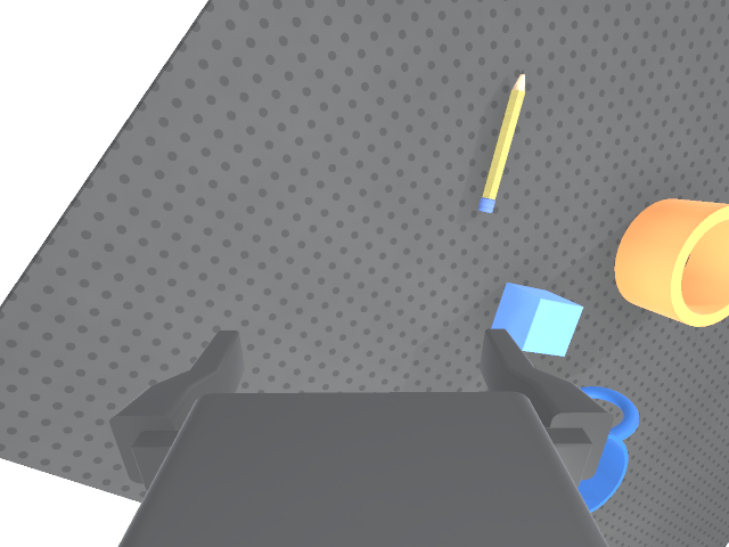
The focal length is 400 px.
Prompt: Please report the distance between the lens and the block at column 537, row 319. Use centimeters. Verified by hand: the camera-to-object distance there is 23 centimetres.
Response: Relative to the camera, the block at column 537, row 319 sits at a depth of 23 centimetres.

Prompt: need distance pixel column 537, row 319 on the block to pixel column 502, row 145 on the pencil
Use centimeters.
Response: The direct distance between pixel column 537, row 319 on the block and pixel column 502, row 145 on the pencil works out to 10.1 centimetres.

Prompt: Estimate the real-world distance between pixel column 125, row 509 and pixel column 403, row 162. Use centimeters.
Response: A straight line from pixel column 125, row 509 to pixel column 403, row 162 would be 122.2 centimetres long.

